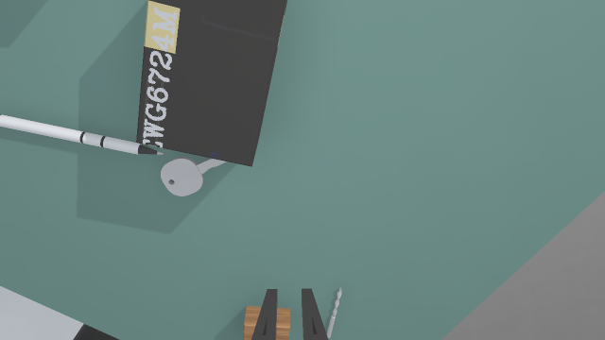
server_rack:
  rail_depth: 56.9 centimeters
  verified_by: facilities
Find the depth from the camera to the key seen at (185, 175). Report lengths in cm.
25.6 centimeters

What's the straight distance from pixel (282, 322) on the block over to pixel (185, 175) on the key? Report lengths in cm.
13.9 centimeters

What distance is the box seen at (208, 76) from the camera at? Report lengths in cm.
18.9 centimeters

